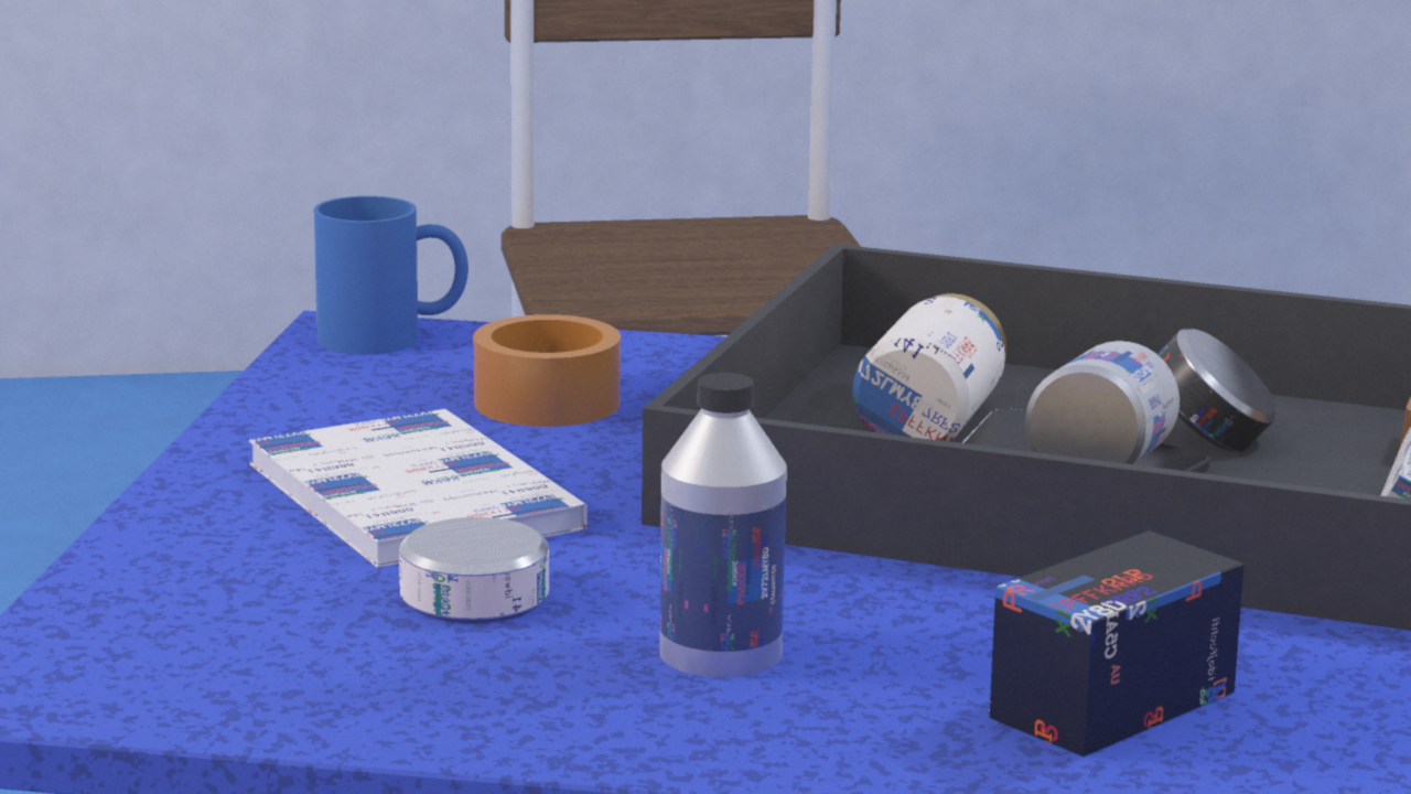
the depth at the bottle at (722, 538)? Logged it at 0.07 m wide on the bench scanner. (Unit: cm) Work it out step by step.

Actual size = 7.0 cm, as given
Edge pixels: (662, 523), (784, 526)
Size in the image = √((784 − 662)² + (526 − 523)²) = 122 px
Focal length ≈ 3130 px
Distance from the camera = focal length × actual size ÷ size in the image = 3130 × 7.0 ÷ 122 = 179.6 cm
